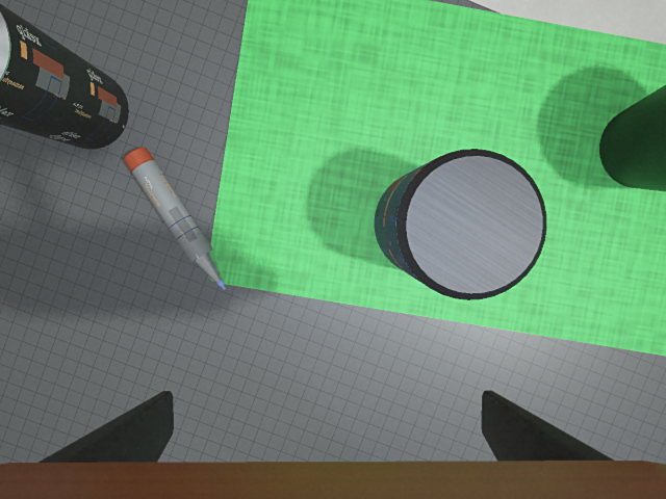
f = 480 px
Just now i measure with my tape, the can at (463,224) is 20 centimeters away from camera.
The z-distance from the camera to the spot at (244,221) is 29.3 centimeters.
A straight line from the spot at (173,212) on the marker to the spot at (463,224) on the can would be 16.6 centimeters long.
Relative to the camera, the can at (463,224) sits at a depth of 20 centimeters.
